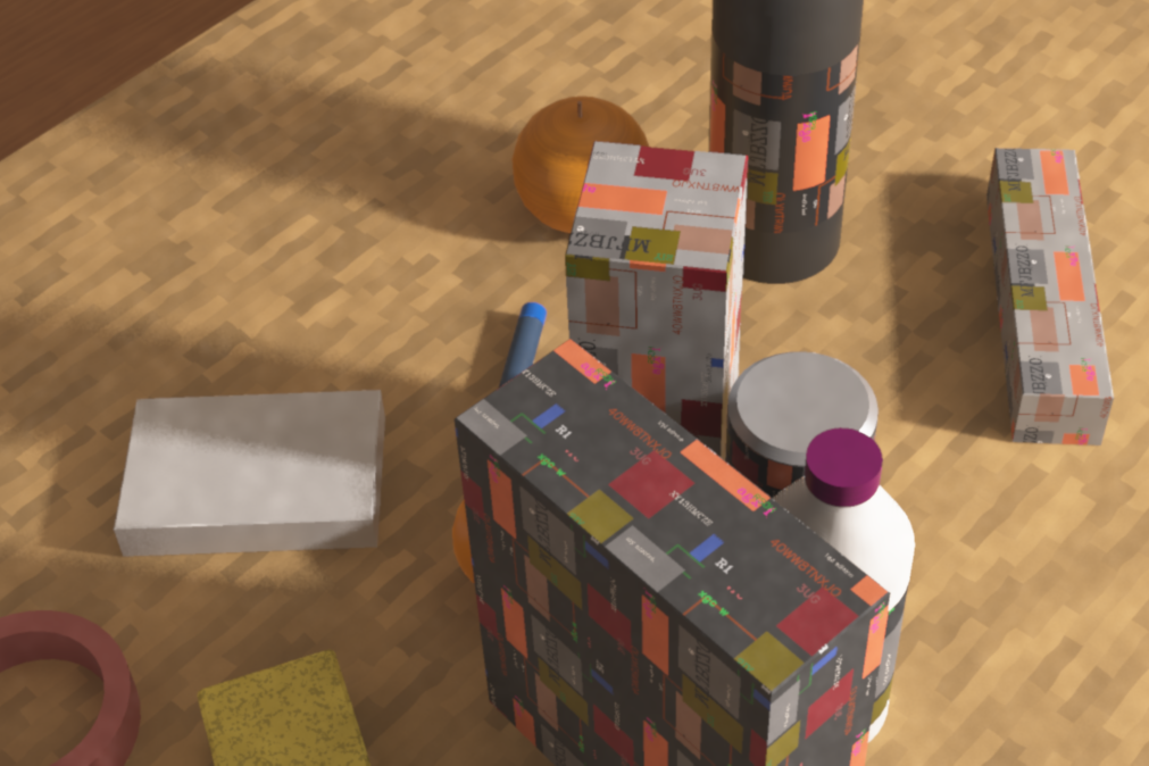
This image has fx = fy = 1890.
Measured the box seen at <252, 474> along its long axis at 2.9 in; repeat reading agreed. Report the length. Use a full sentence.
Along its longest axis, the box seen at <252, 474> measures 2.9 in.
